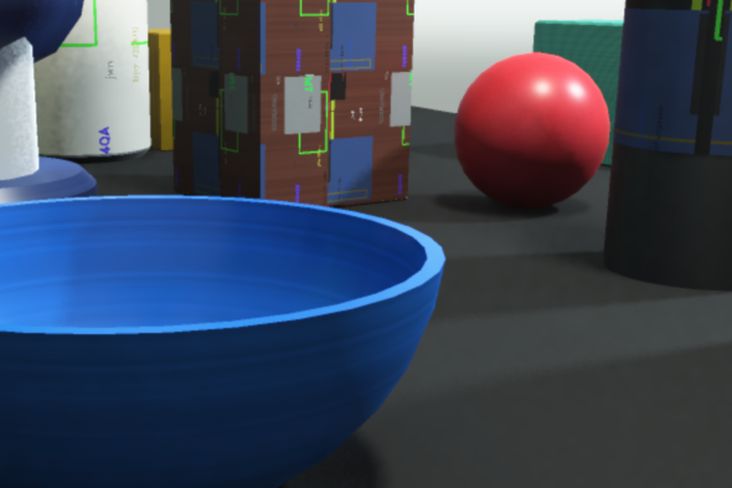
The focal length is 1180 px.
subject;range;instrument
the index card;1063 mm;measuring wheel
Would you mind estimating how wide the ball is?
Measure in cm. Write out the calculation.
Distance from the camera ~ 45.9 cm
Endpoints: (475, 186), (586, 75)
Apparent size = sqrt((586 - 475)**2 + (186 - 75)**2) = 157 px
True size = distance from the camera * apparent size / focal length = 45.9 * 157 / 1180 = 6.1 cm
